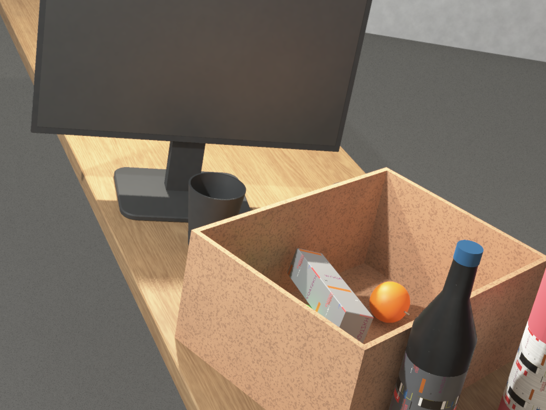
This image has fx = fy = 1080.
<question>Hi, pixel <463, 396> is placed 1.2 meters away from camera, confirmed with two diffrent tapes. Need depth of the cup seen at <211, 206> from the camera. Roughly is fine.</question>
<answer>1.3 meters.</answer>
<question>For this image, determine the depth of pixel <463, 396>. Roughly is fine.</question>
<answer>The camera is 1.2 meters from pixel <463, 396>.</answer>
